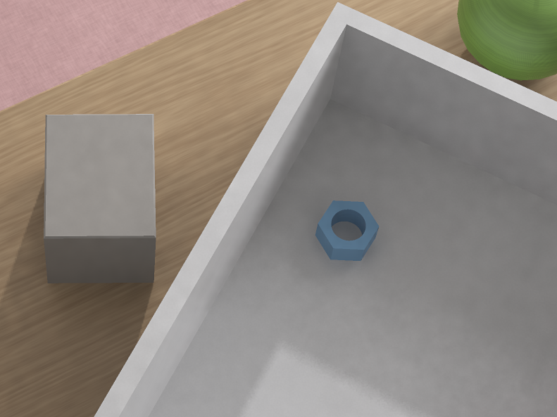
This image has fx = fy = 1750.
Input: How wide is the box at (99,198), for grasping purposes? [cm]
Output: I'd put it at 5.1 centimetres.
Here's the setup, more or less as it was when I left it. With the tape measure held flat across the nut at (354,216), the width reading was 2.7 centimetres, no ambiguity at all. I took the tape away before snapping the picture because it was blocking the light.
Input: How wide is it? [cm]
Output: The stated value is 2.7 centimetres.
